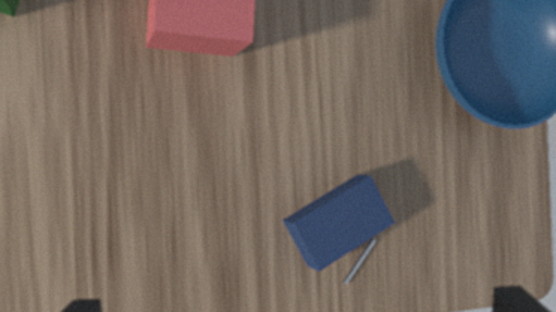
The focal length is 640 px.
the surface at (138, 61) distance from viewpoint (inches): 16.3
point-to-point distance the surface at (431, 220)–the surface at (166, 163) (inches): 7.9
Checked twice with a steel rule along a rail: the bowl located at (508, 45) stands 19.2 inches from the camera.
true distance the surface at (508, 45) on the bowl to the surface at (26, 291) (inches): 15.1
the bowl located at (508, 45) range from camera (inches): 19.2
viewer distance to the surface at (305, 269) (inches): 17.5
